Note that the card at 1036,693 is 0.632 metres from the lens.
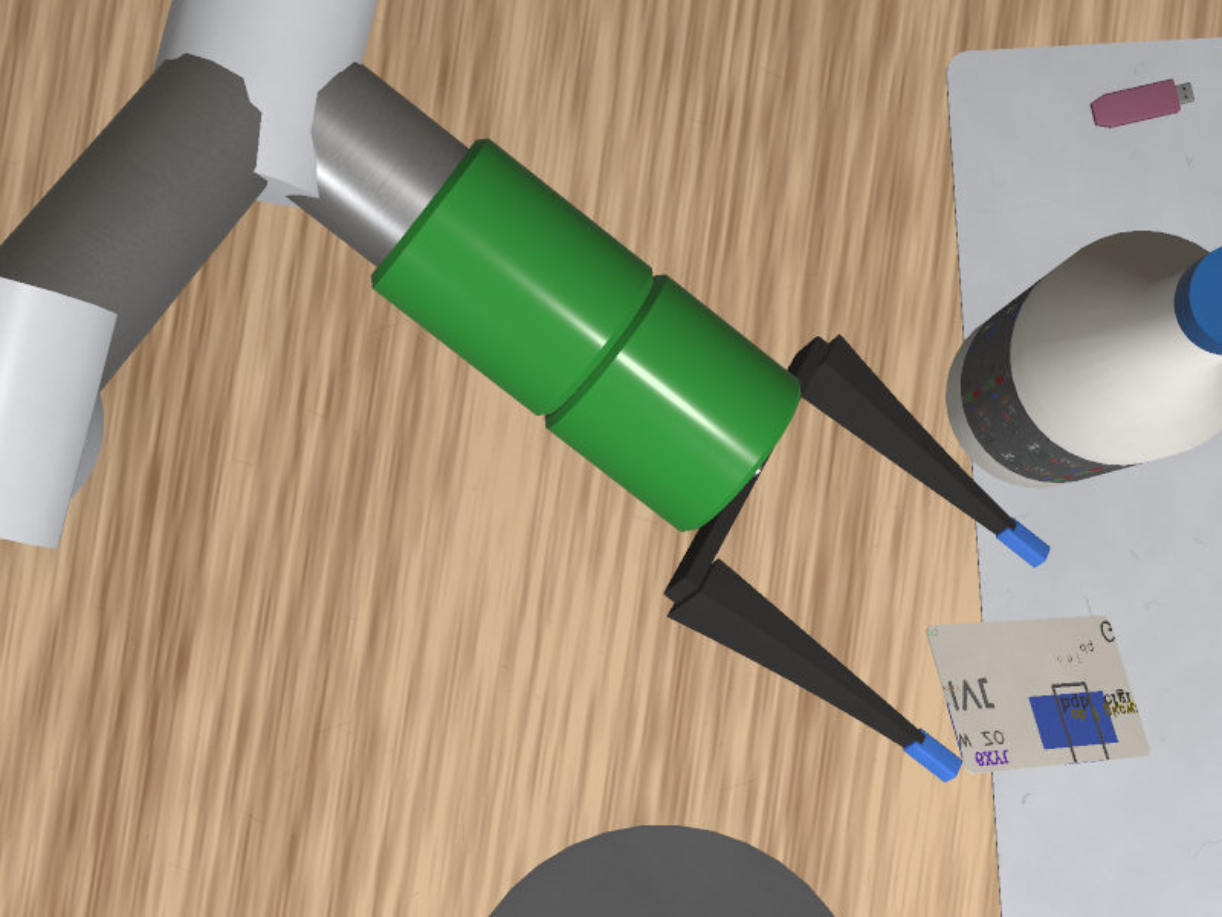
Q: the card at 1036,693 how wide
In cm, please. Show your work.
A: Distance from the camera ≈ 63.2 cm (your figure)
Opposite edges: (1030, 620), (1045, 766)
Size in pixels = sqrt((1045 - 1030)^2 + (766 - 620)^2) = 147 px
Focal length ≈ 2210 px
Physical size = distance from the camera * size in pixels / focal length = 63.2 * 147 / 2210 = 4.2 cm
